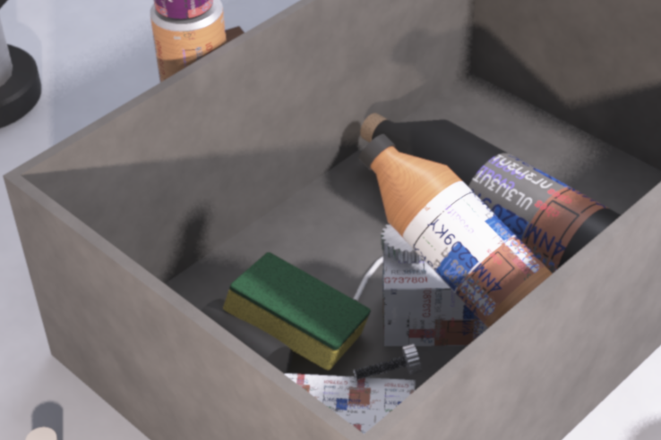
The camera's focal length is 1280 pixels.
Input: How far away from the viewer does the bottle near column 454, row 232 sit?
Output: 1024 millimetres
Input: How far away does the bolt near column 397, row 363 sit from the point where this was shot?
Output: 1053 millimetres
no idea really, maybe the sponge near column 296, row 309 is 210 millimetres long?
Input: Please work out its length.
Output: 117 millimetres
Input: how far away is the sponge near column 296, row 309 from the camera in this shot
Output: 1132 millimetres
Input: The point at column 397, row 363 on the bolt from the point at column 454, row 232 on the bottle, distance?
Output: 120 millimetres
